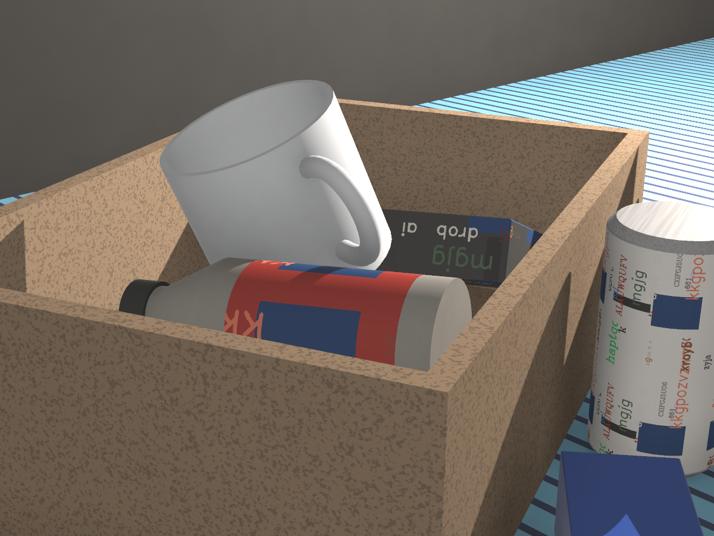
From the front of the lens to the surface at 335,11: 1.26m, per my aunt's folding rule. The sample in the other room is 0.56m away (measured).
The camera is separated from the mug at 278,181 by 0.55m.
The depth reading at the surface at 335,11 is 1.26m.
